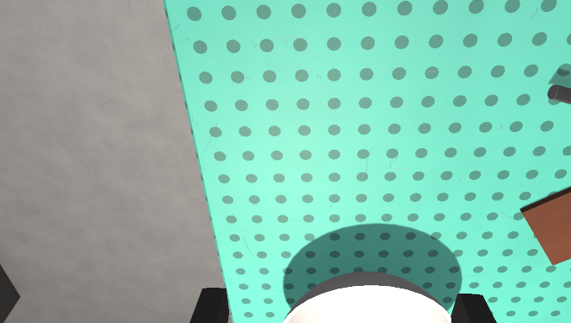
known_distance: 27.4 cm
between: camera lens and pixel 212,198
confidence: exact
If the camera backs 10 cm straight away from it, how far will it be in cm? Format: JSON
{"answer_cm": 37.4}

